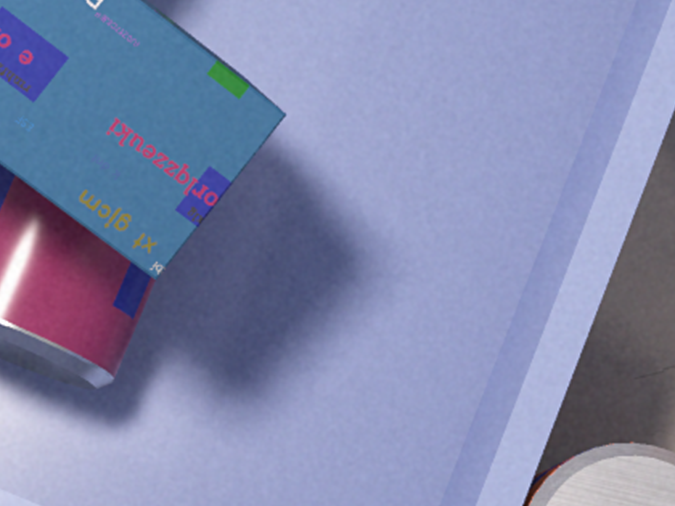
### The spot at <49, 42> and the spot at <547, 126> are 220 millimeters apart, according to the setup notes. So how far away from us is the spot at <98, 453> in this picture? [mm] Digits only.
837

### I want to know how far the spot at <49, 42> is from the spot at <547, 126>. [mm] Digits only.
220

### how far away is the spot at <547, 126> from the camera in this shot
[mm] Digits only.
864

